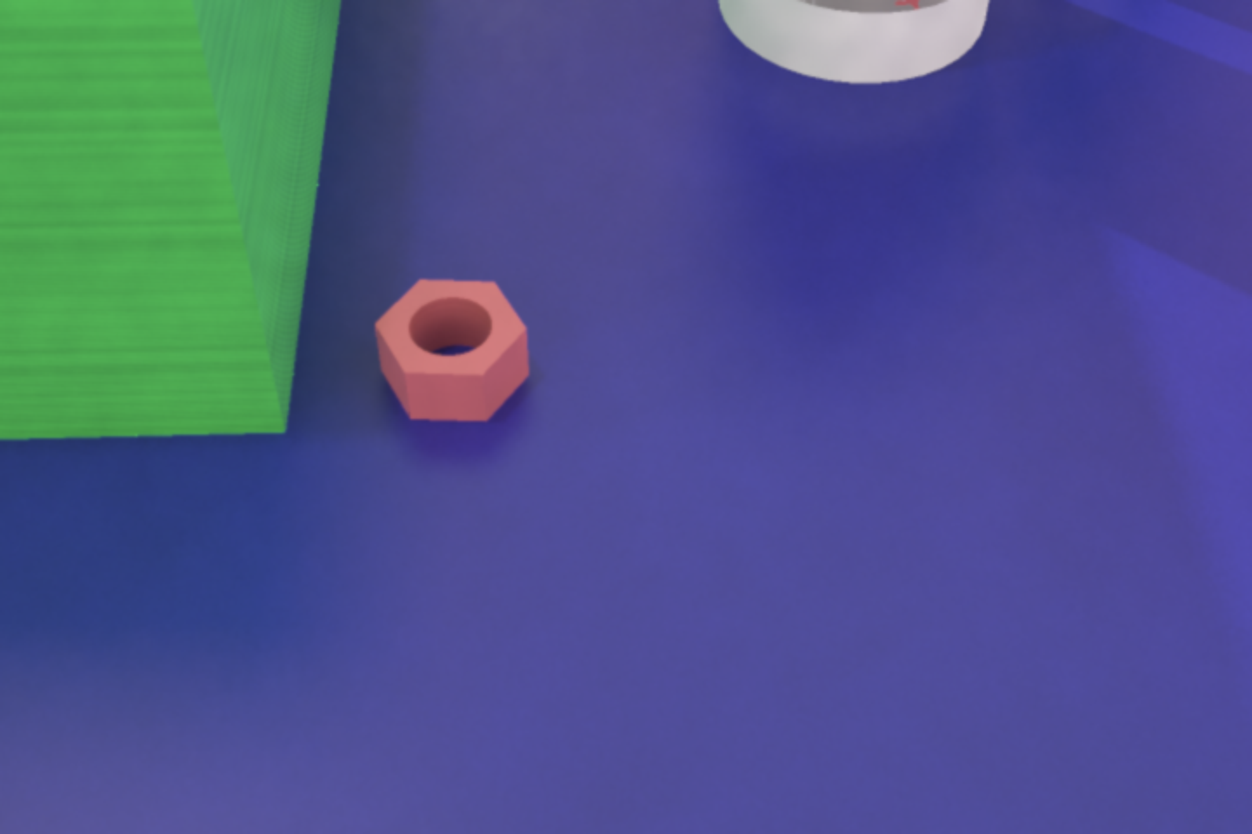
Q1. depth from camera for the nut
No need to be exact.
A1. 26 centimetres

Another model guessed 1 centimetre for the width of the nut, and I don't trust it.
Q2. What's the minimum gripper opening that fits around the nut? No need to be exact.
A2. 2 centimetres

